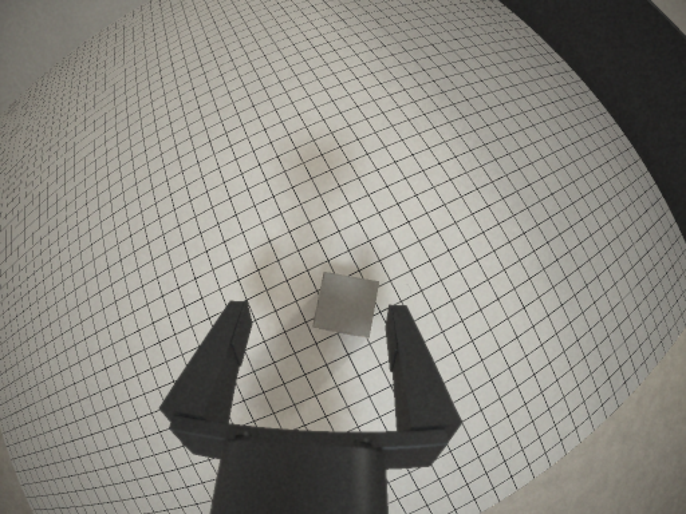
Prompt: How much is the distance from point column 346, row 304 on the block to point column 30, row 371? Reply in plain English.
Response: It comes to 444 millimetres.

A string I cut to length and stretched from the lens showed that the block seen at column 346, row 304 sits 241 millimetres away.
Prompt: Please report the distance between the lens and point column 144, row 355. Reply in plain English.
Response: That's 277 millimetres.

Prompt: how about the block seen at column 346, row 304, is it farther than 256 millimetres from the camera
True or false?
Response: False.

